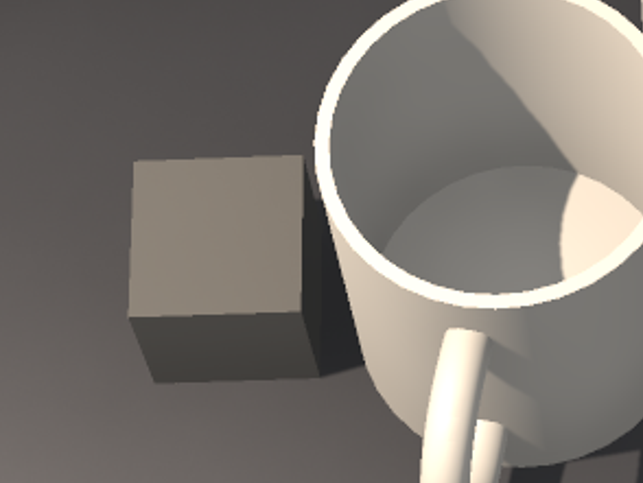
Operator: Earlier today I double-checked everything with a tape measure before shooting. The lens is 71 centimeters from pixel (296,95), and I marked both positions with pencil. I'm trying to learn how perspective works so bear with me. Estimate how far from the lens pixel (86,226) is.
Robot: It's 70.3 centimeters away.
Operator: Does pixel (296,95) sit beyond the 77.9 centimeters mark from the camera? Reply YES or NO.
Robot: NO.
